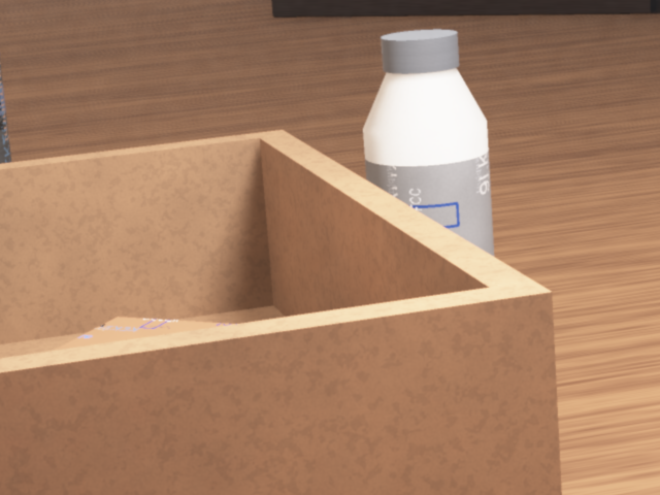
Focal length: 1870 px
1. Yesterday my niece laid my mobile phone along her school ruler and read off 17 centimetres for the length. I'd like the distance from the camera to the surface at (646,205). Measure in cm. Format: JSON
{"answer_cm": 93.3}
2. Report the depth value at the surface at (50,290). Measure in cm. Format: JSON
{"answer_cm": 76.1}
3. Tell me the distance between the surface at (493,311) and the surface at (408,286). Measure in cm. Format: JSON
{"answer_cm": 9}
